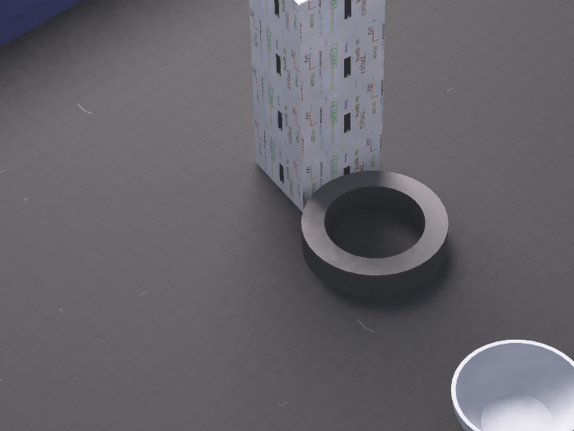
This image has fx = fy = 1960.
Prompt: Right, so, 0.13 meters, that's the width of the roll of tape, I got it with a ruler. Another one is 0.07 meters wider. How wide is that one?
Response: 0.2 meters

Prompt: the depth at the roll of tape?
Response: about 1.71 meters

